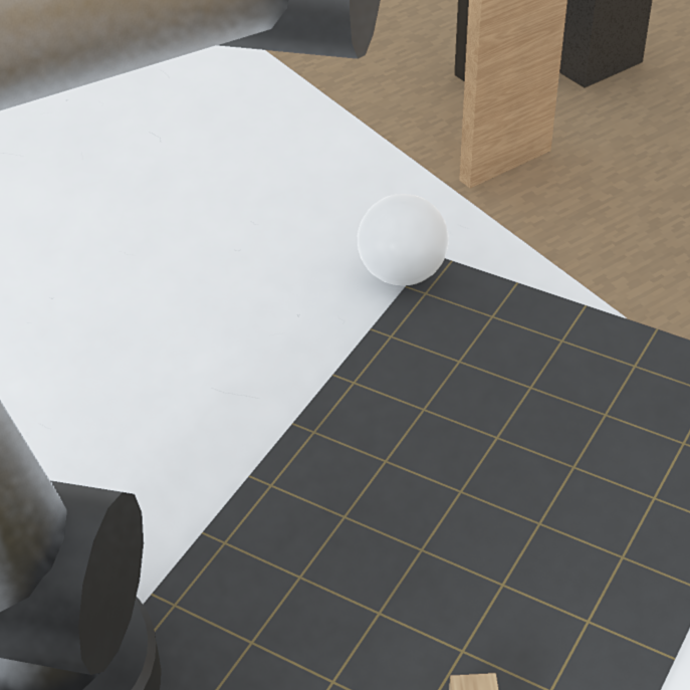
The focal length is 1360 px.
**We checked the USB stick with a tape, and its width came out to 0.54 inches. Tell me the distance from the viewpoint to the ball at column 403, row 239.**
~38 inches

